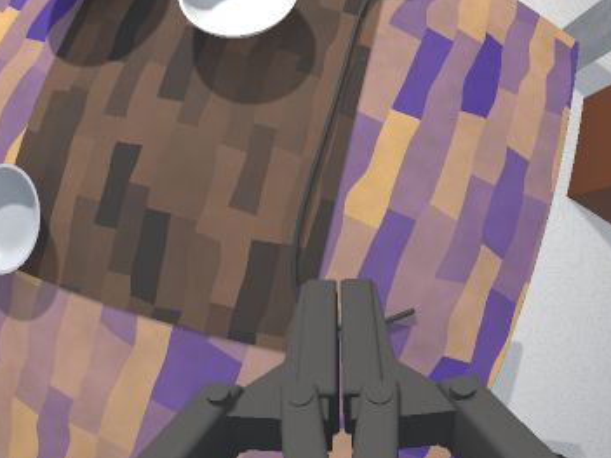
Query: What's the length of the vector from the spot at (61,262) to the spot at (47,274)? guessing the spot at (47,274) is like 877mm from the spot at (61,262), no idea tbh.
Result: about 19mm
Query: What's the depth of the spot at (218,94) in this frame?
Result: about 320mm
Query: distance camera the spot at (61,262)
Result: about 298mm
